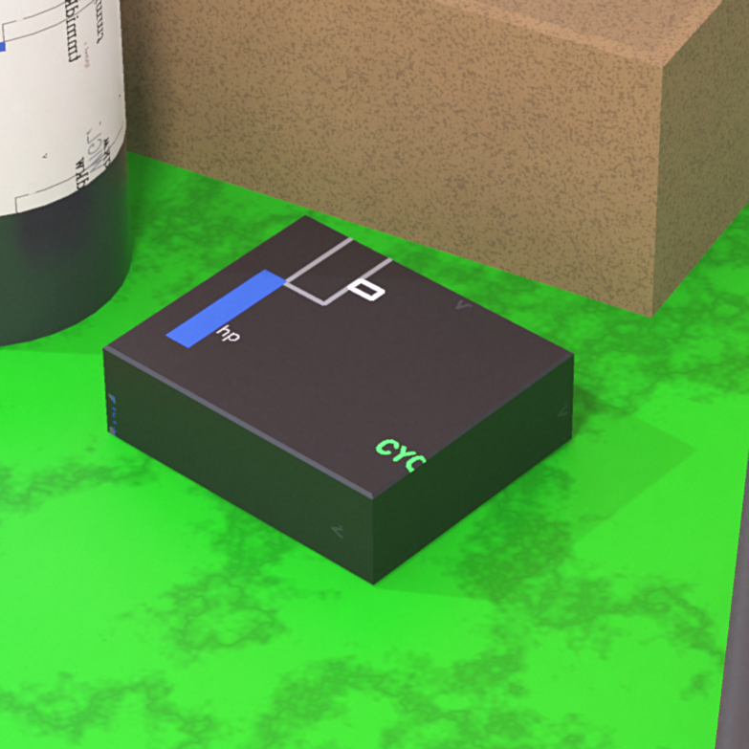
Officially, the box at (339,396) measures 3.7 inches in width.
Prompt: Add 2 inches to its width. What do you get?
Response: It works out to 5.7 inches.

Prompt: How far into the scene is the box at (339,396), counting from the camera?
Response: The camera is 39.2 inches from the box at (339,396).

